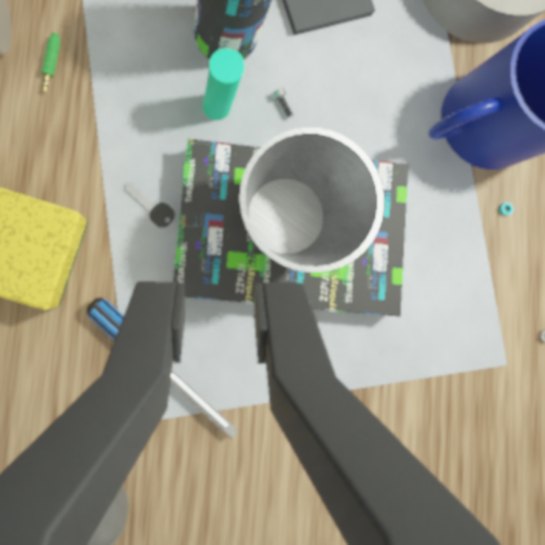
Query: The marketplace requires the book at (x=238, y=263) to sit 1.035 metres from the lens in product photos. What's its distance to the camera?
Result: The book at (x=238, y=263) has a depth from the camera of 0.393 metres.
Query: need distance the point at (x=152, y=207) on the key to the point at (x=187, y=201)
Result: The point at (x=152, y=207) on the key and the point at (x=187, y=201) are 0.036 metres apart.
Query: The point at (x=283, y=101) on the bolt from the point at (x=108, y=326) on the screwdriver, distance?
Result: A straight line from the point at (x=283, y=101) on the bolt to the point at (x=108, y=326) on the screwdriver would be 0.225 metres long.
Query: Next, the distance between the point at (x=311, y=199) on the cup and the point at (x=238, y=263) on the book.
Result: Taking depth into account, the point at (x=311, y=199) on the cup and the point at (x=238, y=263) on the book are 0.073 metres apart.
